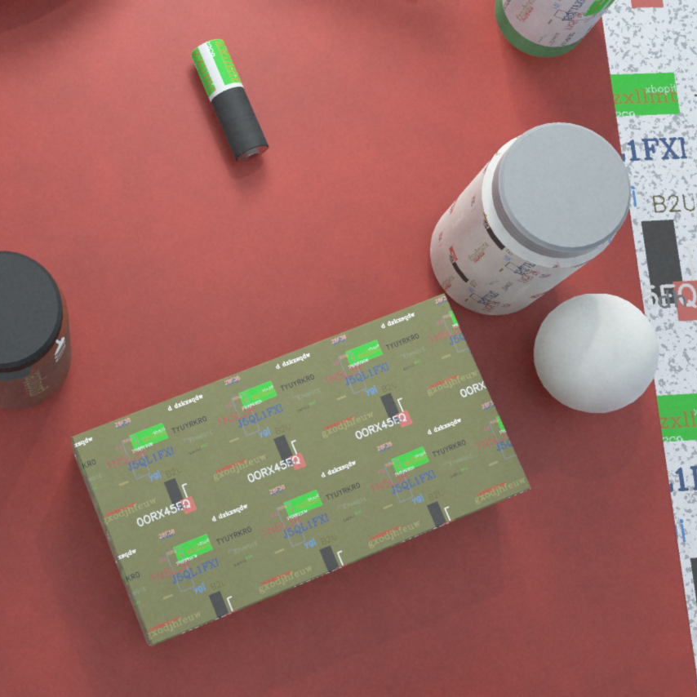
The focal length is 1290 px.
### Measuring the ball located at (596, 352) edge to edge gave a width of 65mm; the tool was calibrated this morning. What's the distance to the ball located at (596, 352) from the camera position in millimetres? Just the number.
691

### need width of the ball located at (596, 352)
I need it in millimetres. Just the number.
65

